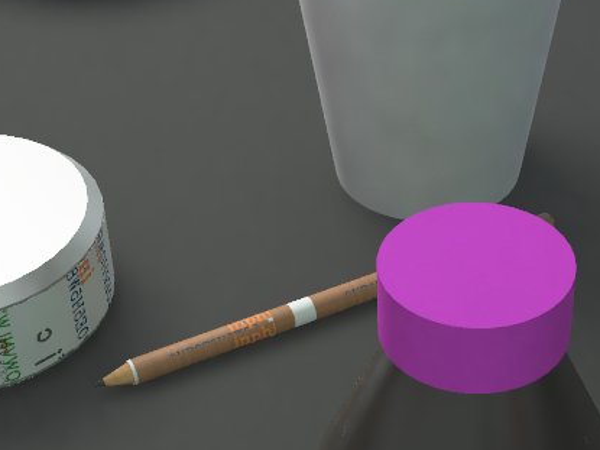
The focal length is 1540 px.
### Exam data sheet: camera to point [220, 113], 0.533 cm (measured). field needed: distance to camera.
Roughly 0.533m. The 0.533 cm figure must have the wrong number or unit.

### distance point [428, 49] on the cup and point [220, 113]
roughly 0.121m

